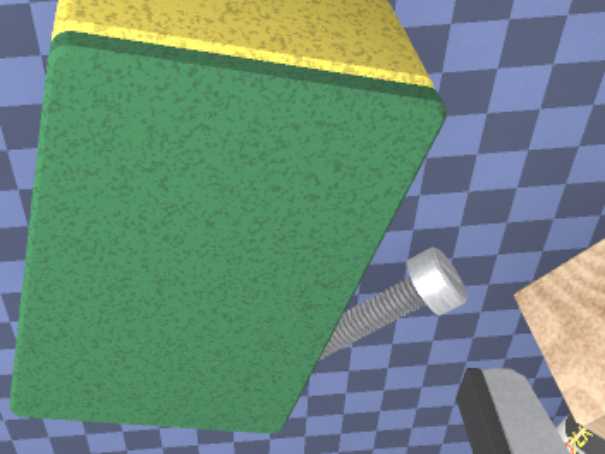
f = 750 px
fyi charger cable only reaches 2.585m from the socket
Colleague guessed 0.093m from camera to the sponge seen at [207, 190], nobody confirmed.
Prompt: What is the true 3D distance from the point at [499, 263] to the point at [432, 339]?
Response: ~0.033m

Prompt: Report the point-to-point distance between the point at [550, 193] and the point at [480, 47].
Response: ~0.05m

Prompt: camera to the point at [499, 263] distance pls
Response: ~0.205m

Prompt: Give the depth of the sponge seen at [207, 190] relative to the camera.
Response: ~0.122m

